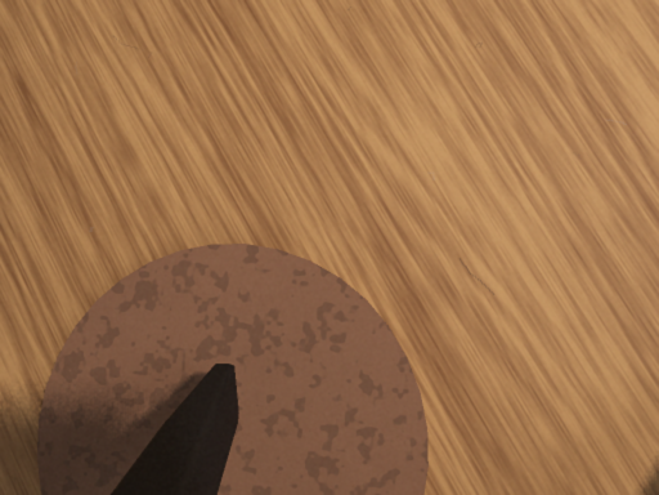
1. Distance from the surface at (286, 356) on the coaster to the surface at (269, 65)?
7.2 cm
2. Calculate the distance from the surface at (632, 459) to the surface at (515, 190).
6.5 cm
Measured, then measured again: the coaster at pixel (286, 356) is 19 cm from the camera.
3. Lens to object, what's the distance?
19 cm
